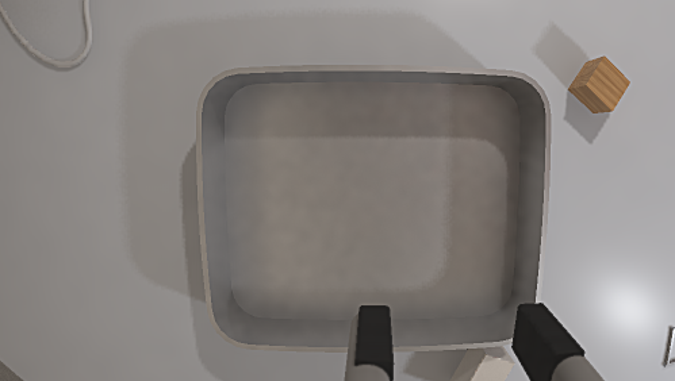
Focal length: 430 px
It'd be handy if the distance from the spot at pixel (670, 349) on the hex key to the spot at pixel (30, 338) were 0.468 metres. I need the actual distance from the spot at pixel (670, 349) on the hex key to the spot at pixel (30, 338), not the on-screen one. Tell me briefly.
About 0.594 metres, straight-line.
